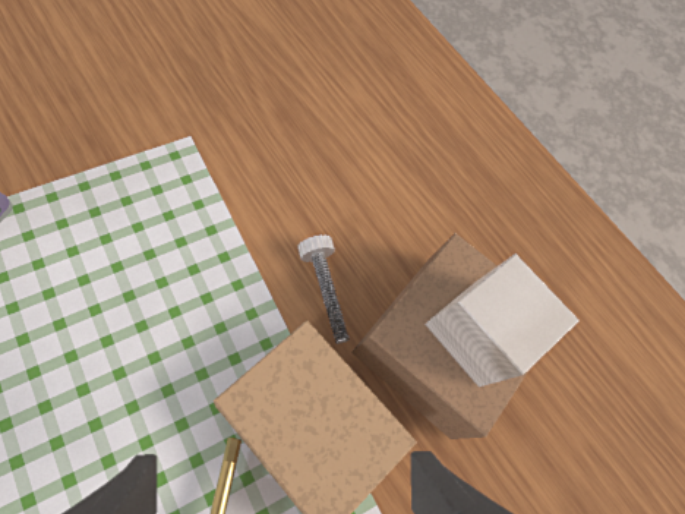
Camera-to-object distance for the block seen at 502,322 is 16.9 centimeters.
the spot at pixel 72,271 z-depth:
20.6 centimeters
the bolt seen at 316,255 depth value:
22.4 centimeters
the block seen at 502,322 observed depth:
16.9 centimeters
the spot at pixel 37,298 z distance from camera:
19.8 centimeters
